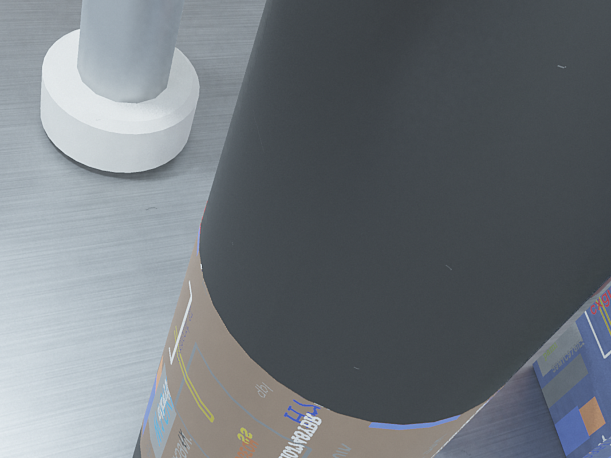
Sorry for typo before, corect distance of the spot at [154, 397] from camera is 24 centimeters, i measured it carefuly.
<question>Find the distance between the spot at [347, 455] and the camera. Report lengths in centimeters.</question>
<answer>18.5 centimeters</answer>
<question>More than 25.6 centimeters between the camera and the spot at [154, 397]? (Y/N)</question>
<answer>N</answer>
